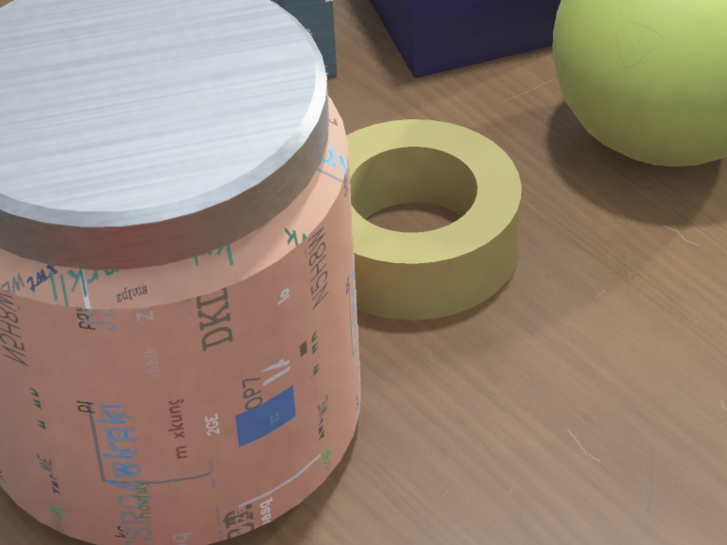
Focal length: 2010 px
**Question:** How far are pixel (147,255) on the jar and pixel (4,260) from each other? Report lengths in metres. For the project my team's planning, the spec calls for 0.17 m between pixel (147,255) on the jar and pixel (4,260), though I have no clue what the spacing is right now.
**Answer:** 0.03 m

